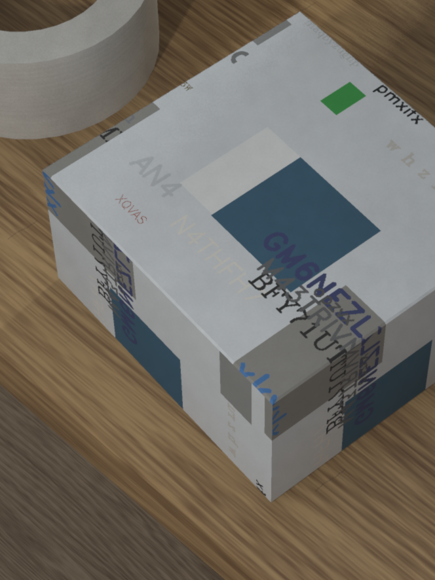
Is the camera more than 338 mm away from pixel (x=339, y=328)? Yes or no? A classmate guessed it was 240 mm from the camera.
yes
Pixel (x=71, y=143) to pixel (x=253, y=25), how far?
104 mm
